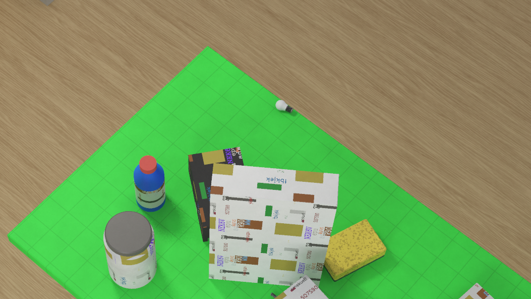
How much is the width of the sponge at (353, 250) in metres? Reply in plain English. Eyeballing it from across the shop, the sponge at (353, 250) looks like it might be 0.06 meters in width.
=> I'd estimate 0.08 meters.
